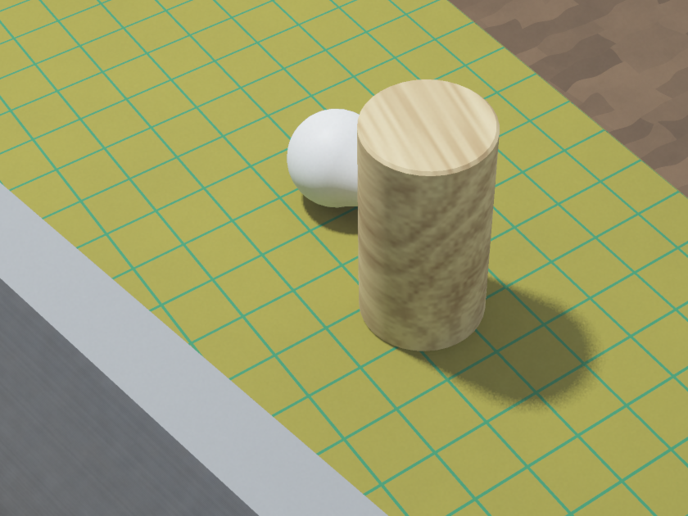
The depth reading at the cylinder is 33.9 cm.
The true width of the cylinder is 3.3 cm.
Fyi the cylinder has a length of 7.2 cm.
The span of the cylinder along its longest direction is 7.2 cm.
